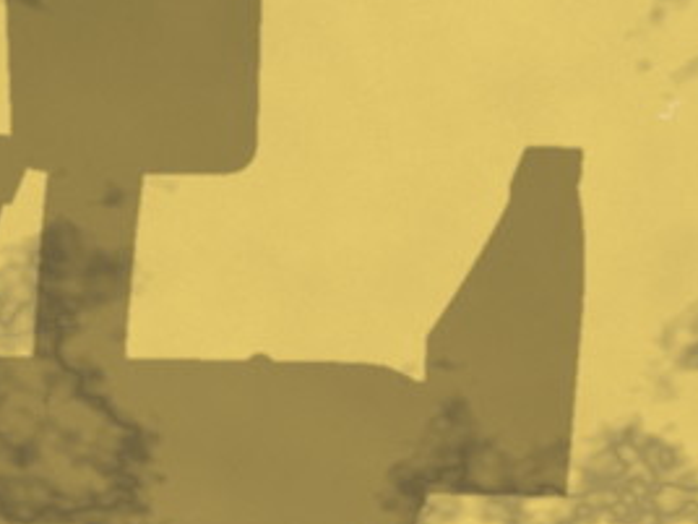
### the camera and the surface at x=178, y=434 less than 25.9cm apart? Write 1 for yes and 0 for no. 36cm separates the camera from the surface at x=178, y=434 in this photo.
0

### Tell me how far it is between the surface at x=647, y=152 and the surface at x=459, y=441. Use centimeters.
~9cm

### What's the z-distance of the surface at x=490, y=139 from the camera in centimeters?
~31.2cm

